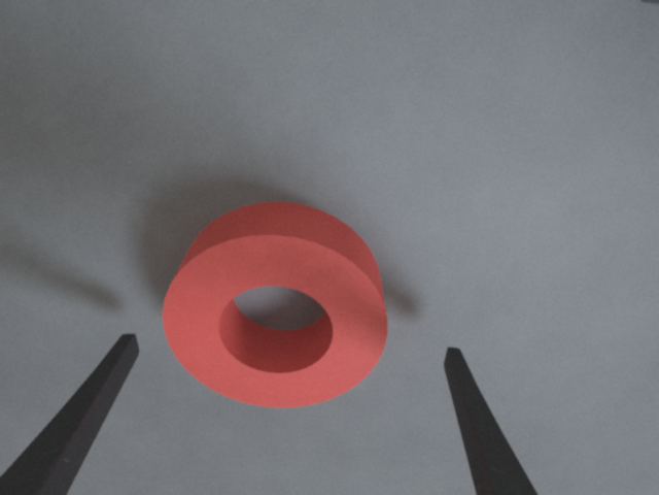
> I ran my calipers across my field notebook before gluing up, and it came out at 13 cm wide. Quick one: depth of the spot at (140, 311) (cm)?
Approx. 14.7 cm
